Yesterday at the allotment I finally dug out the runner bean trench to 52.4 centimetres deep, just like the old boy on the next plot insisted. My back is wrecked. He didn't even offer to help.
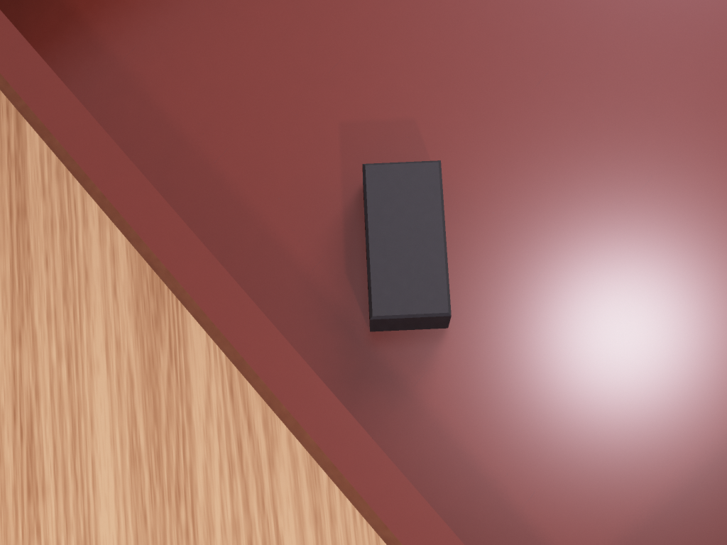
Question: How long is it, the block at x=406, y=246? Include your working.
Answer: Distance ≈ 40.8 cm
Edge pixels: (402, 162), (410, 329)
Apparent span = √((410 − 402)² + (329 − 162)²) = 167 px
Focal length ≈ 1180 px
Real span = distance × apparent span ÷ focal length = 40.8 × 167 ÷ 1180 = 5.8 cm
